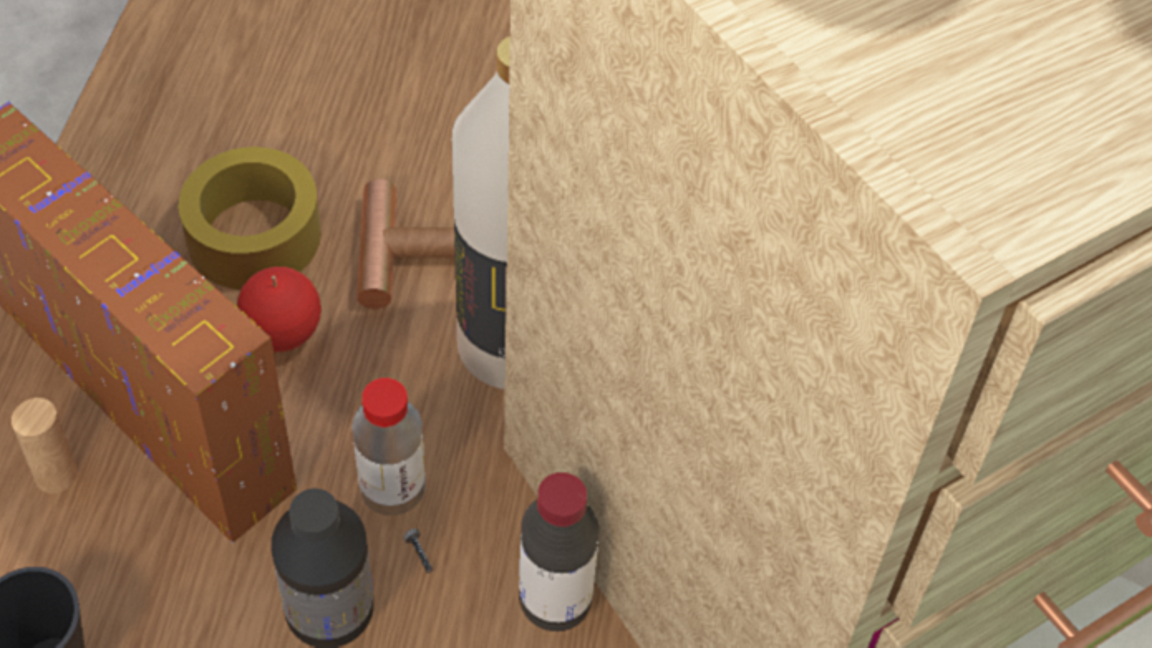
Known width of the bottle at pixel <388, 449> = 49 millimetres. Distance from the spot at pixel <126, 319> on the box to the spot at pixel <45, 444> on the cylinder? 164 millimetres.
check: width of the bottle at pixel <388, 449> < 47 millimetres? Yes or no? No.
